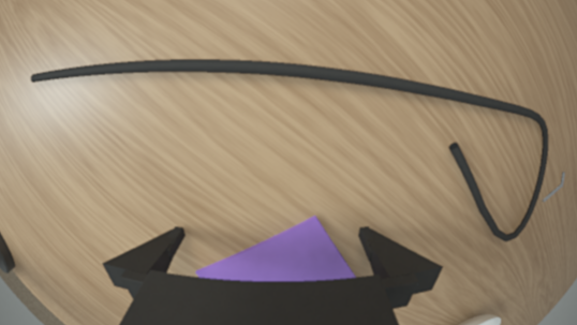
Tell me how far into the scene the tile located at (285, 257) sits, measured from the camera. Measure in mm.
133
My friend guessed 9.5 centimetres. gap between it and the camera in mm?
133
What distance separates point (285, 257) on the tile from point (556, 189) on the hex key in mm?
254
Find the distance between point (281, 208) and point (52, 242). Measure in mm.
226
